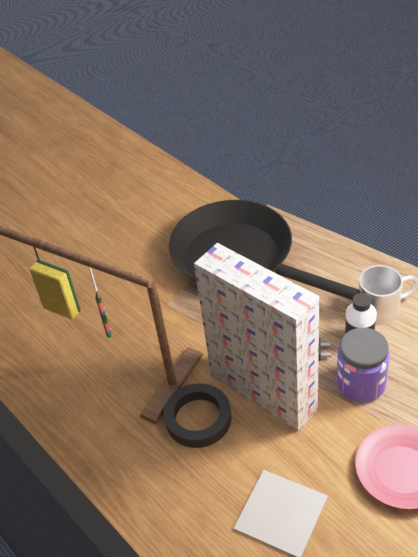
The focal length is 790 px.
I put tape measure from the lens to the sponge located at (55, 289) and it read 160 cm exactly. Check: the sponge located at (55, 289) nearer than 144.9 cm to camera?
no

